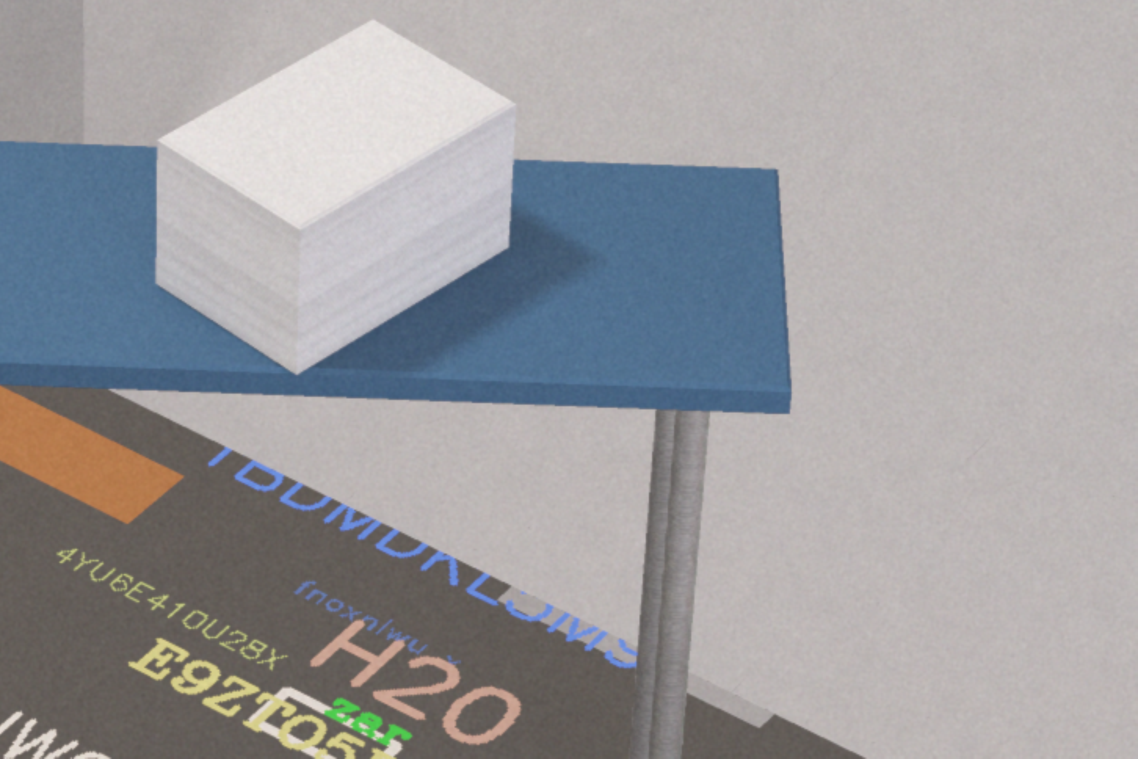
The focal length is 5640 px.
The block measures 0.2 feet across.
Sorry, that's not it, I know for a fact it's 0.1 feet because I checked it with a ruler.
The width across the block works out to 0.1 feet.
